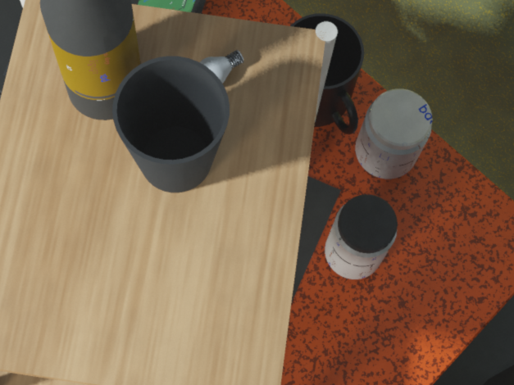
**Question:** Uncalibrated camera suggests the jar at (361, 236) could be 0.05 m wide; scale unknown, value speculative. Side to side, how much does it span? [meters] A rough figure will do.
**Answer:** 0.06 m

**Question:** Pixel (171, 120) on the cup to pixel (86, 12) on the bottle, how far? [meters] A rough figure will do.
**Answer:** 0.16 m

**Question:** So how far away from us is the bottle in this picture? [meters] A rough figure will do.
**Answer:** 0.66 m

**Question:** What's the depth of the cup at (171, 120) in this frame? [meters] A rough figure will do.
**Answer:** 0.79 m

